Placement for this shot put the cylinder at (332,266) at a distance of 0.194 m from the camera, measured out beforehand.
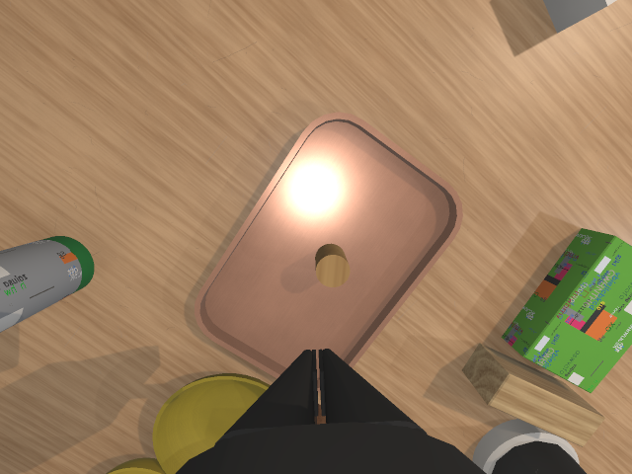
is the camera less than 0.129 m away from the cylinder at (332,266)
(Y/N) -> N.
